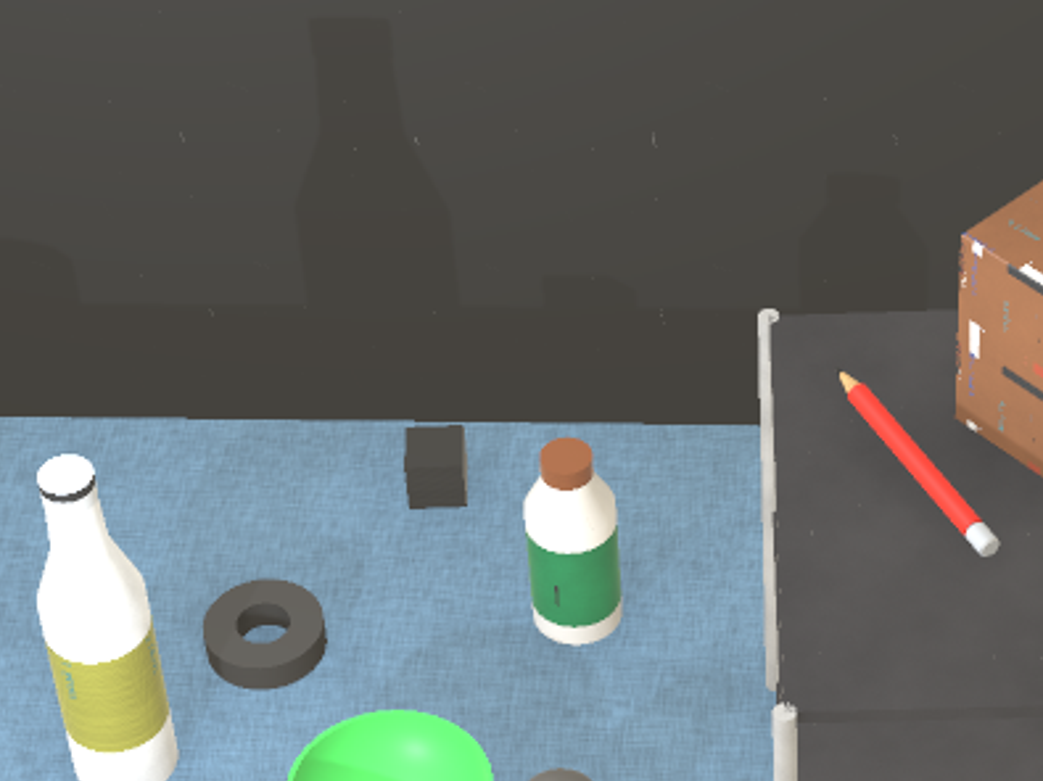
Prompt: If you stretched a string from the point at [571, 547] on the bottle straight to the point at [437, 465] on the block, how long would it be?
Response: 15 cm

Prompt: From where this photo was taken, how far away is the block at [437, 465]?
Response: 218 cm

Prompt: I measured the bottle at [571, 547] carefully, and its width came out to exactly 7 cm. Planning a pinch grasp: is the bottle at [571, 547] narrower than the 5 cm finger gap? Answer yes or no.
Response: no

